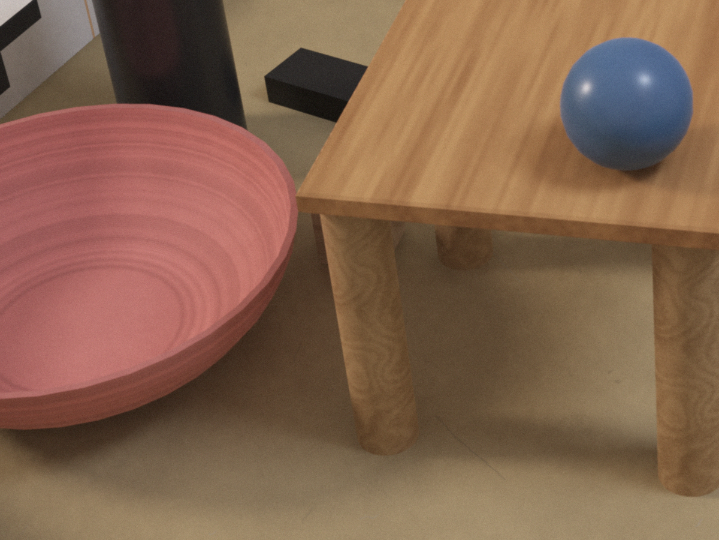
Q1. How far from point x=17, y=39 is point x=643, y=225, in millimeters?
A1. 400mm or so.

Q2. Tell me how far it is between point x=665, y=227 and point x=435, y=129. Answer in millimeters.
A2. 91mm or so.

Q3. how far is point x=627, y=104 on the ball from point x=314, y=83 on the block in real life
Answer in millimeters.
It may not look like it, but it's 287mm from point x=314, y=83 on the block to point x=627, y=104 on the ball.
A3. I get 287mm.

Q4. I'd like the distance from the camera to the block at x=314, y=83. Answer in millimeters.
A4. It's 773mm away.

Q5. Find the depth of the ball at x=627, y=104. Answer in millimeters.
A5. 505mm from the camera.

